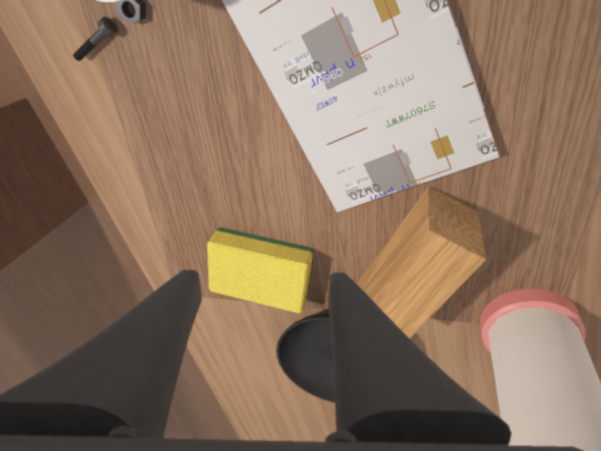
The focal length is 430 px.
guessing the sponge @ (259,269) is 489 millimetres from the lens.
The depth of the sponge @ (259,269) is 436 millimetres.
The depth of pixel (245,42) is 335 millimetres.
